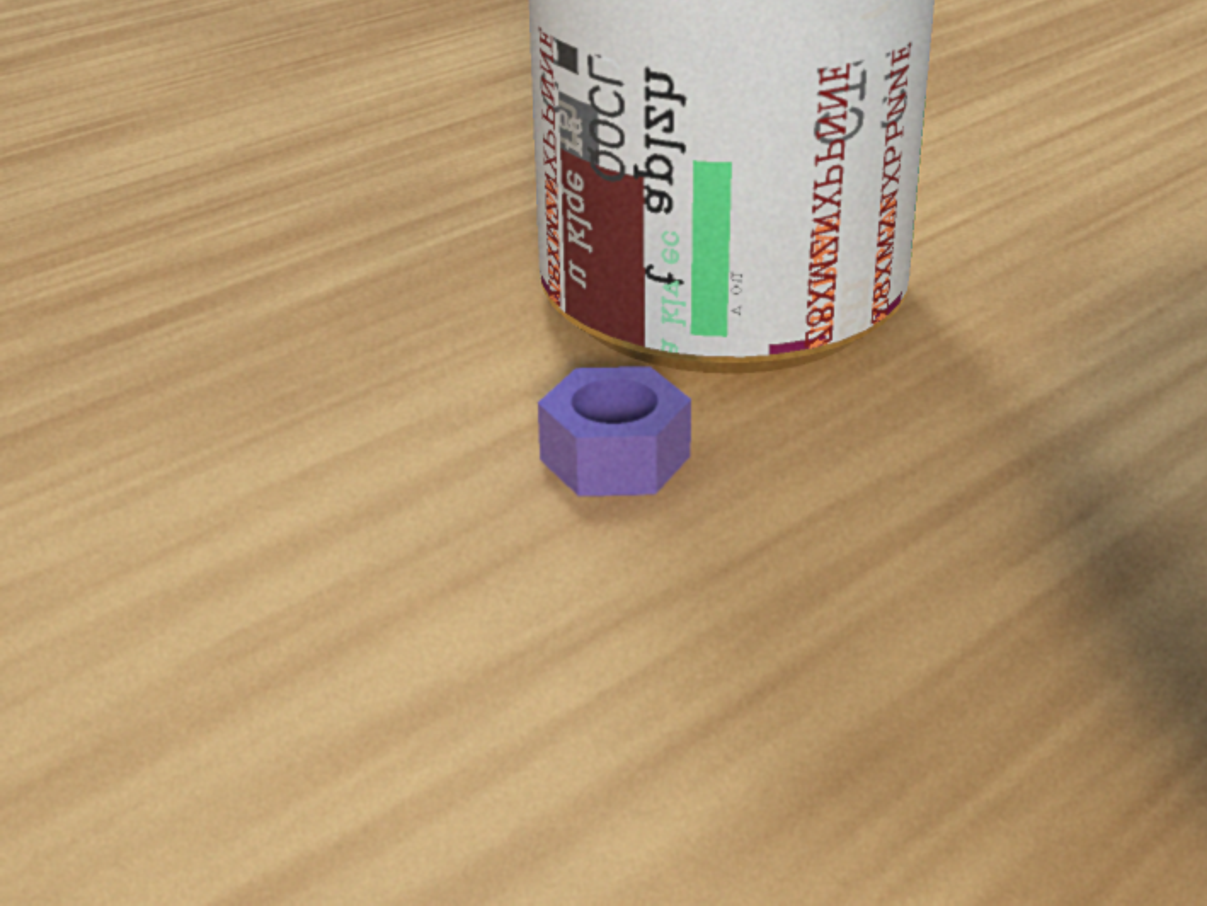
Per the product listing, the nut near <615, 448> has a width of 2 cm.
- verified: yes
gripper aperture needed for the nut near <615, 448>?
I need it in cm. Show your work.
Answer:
True span ≈ 2.0 cm (given)
No estimate is needed, so the answer is 2.0 cm.
